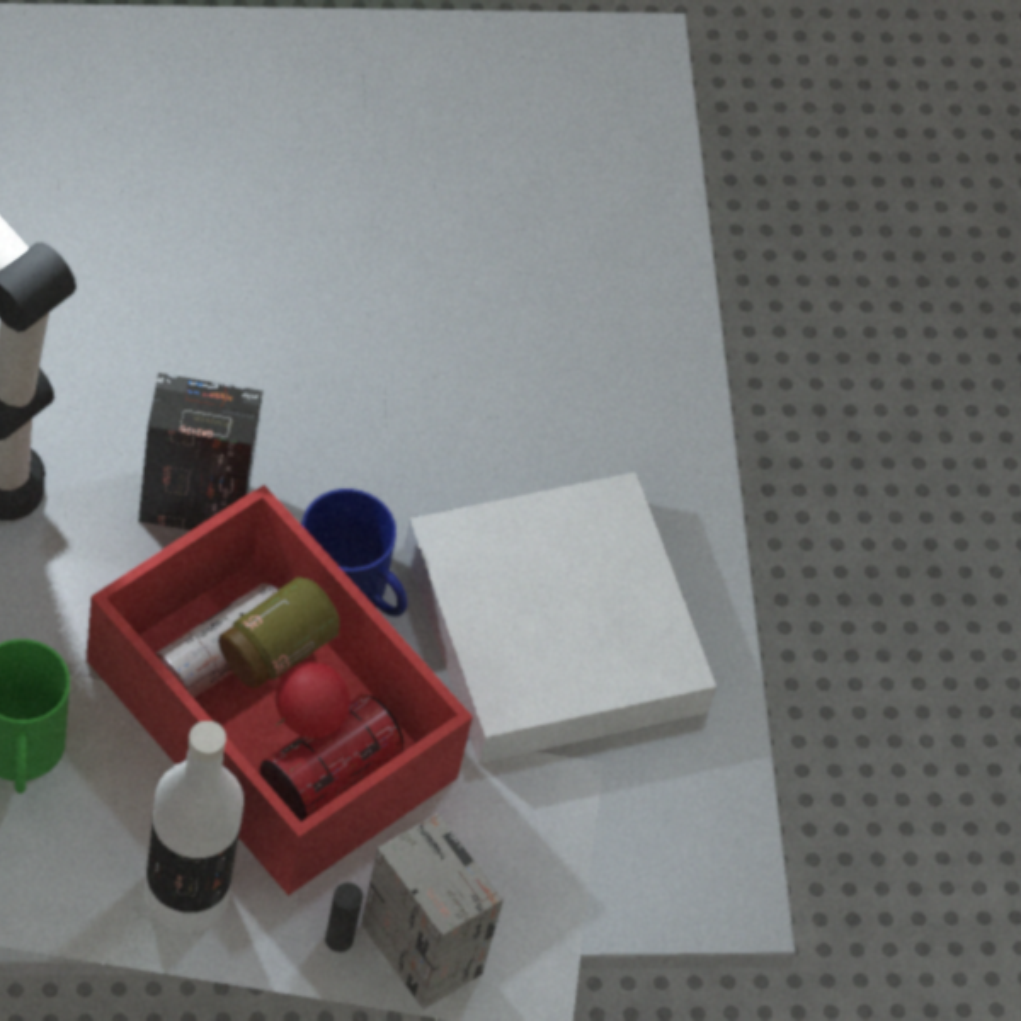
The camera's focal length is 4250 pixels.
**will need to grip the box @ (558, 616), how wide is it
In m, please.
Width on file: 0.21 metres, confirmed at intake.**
0.21 metres wide.

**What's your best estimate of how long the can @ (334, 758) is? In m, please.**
0.12 metres end to end.

